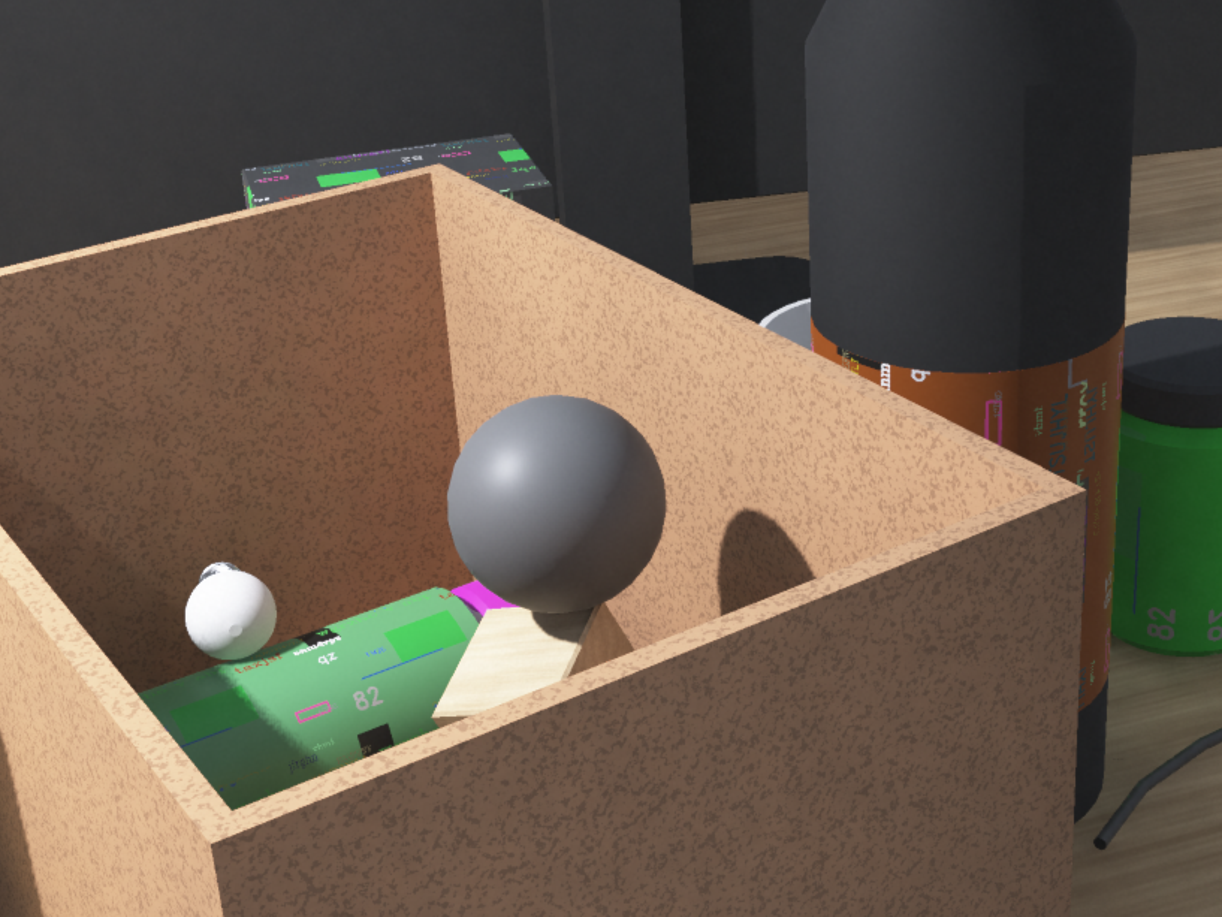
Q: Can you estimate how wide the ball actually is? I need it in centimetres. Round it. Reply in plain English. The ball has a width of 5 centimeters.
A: The physical width of the ball comes out to 5 centimeters.
